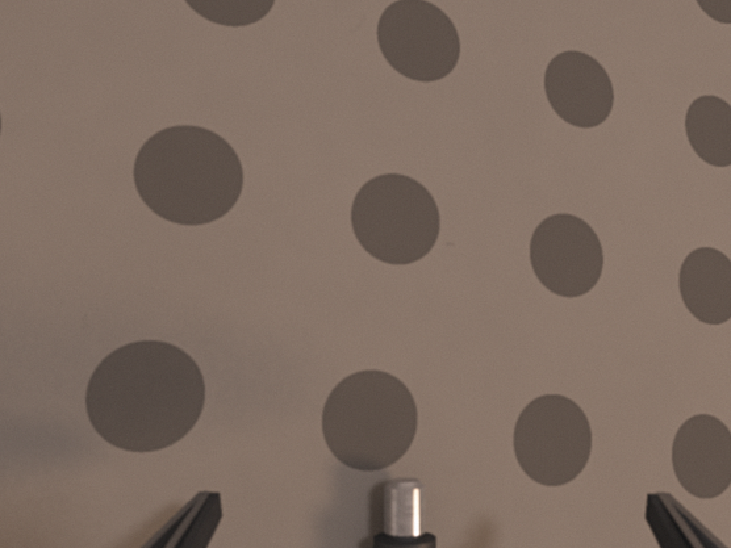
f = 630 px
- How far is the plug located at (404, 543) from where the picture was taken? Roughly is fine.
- Around 15 cm.
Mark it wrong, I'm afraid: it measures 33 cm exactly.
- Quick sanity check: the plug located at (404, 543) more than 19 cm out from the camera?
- Yep.
